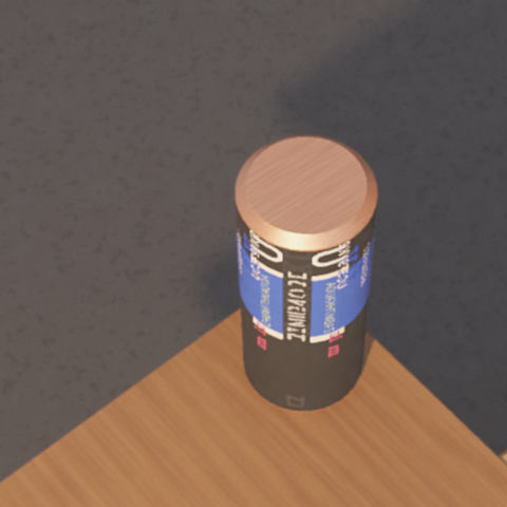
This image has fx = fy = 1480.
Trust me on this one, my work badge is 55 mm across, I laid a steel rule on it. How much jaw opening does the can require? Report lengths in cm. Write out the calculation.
Distance from the camera ≈ 57.7 cm
Edges: (239, 273), (370, 273)
Span in the image = 370 − 239 = 131 px
Real span = distance from the camera × span in the image ÷ focal length = 57.7 × 131 ÷ 1480 = 5.1 cm
